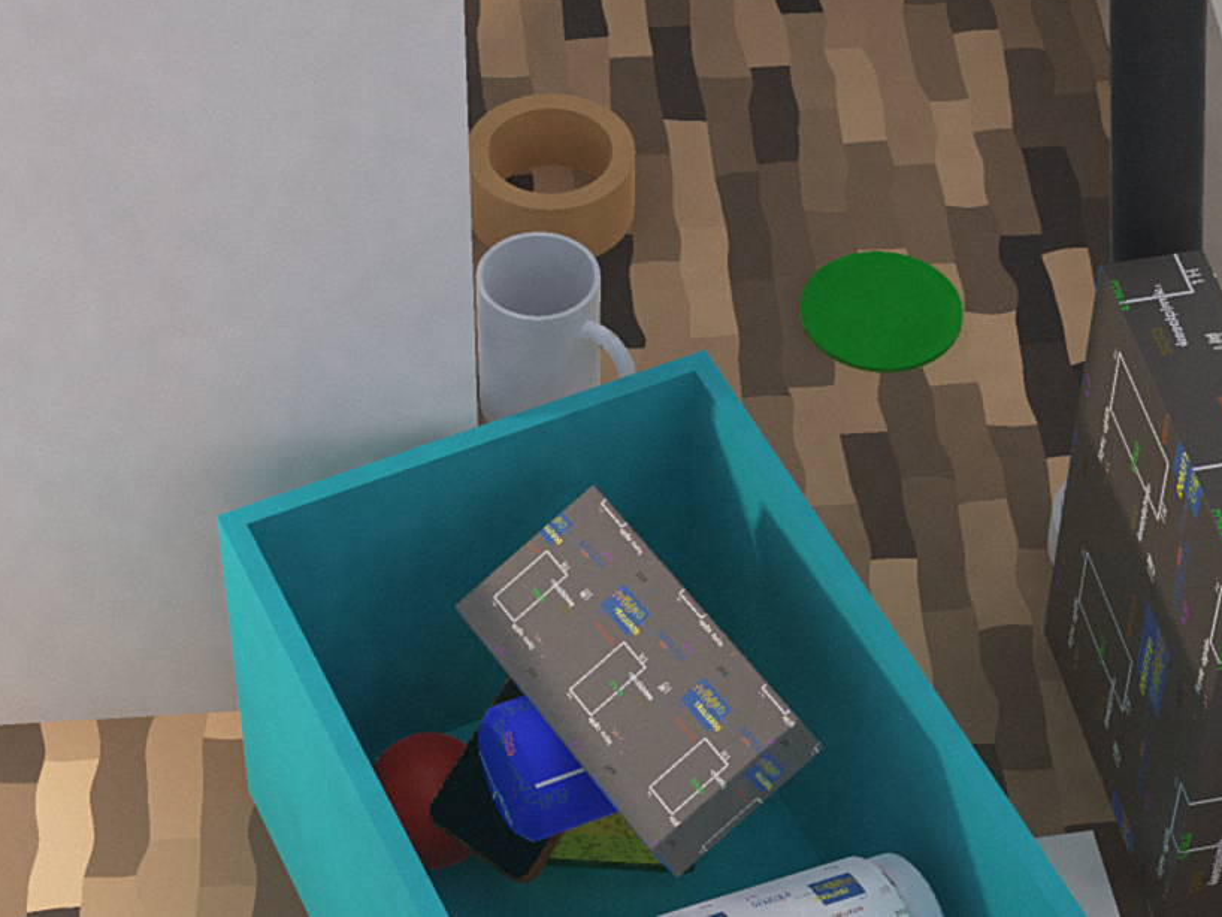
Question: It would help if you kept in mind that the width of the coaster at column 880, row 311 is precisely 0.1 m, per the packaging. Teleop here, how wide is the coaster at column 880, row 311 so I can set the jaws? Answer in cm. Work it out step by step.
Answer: Real size ~ 10.0 cm (from the question)
Answer: 10.0 cm
